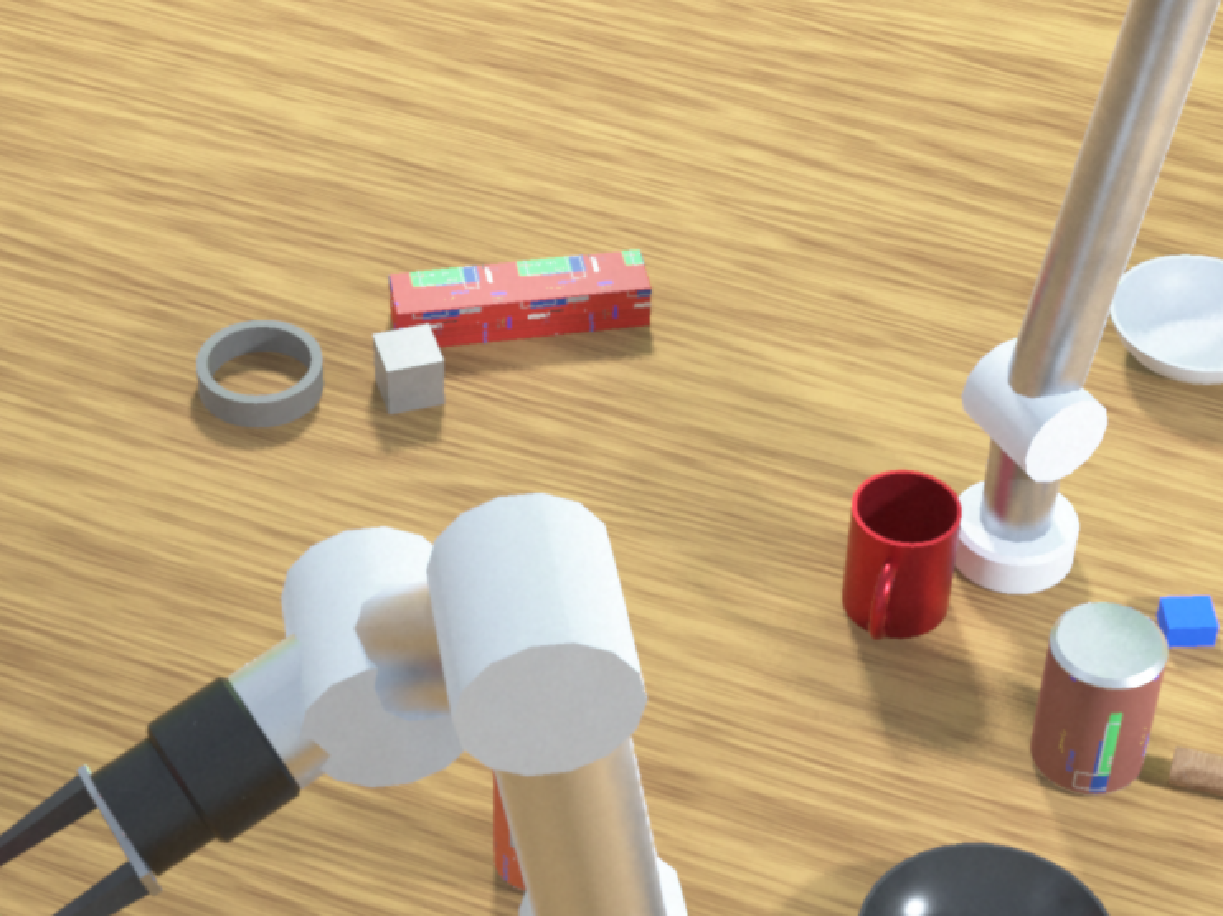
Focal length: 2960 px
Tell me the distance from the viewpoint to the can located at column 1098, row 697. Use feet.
6 ft
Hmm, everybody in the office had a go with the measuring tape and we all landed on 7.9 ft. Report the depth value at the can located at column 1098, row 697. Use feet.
7.9 ft
